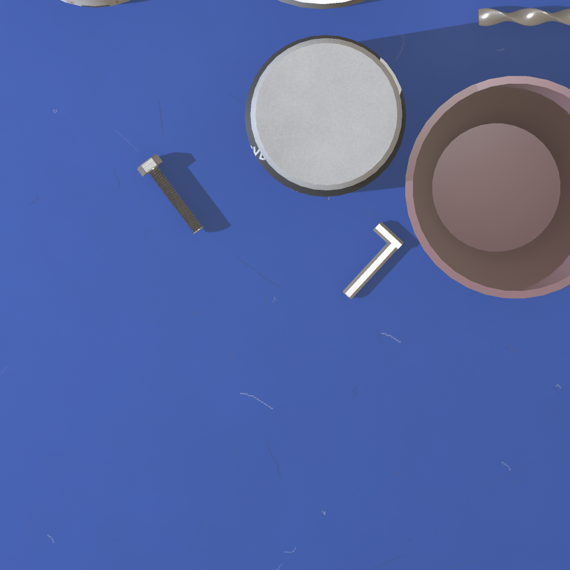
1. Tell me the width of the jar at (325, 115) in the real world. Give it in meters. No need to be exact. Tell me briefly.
Close to 0.06 m.
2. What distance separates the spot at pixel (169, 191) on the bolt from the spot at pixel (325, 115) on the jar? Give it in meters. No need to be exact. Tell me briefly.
Approximately 0.11 m.
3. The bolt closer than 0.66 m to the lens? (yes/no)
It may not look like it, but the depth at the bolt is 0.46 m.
yes
